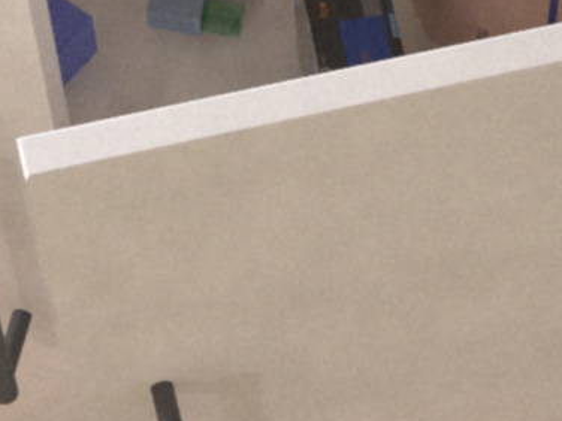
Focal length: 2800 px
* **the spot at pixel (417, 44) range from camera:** 108 cm.
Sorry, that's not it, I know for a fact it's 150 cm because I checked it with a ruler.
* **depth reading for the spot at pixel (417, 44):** 150 cm.
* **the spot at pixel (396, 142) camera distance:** 116 cm.
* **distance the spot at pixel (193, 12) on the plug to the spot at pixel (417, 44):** 12 cm.
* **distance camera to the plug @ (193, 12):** 149 cm.
